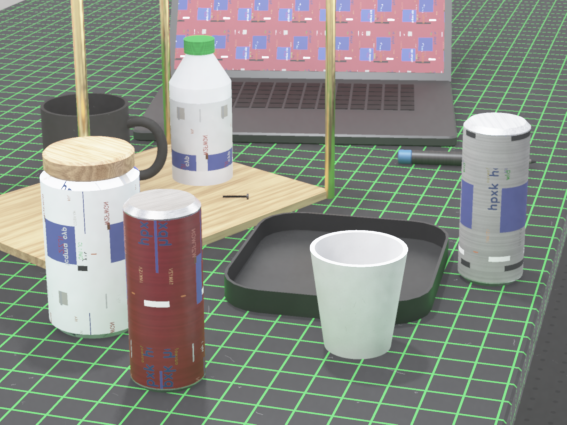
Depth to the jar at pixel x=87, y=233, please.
0.999 meters
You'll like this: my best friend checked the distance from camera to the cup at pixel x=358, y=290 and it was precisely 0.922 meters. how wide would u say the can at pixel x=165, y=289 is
0.05 meters
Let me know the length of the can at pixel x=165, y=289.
0.134 meters
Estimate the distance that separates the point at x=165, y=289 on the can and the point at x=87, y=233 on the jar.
0.101 meters
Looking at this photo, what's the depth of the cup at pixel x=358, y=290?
0.922 meters
